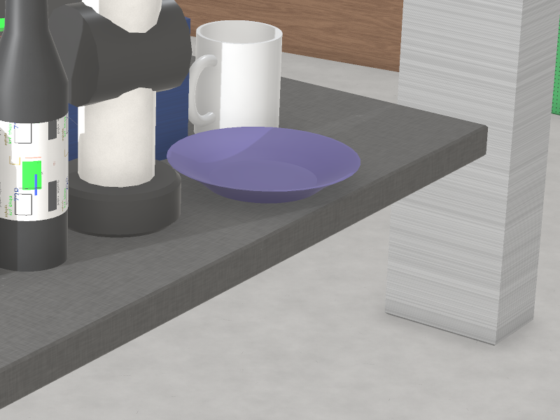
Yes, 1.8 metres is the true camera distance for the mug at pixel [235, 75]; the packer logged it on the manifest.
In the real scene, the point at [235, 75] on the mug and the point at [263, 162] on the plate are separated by 0.08 metres, point to point.
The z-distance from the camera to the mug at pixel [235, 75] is 1.8 metres.
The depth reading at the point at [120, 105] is 1.6 metres.
